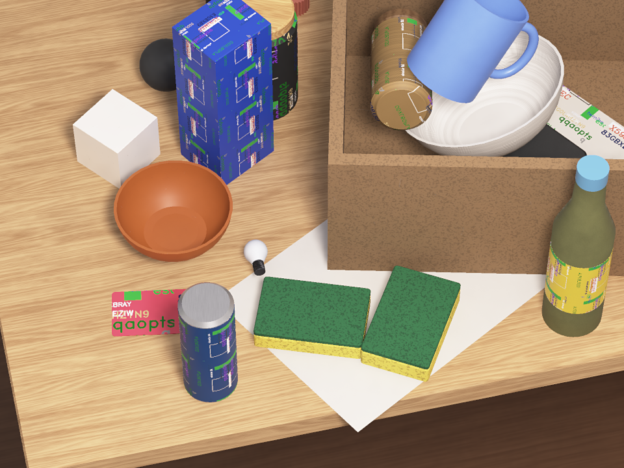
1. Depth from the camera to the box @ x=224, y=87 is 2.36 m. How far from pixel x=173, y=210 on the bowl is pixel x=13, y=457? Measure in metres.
0.74
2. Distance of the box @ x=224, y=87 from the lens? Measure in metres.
2.36
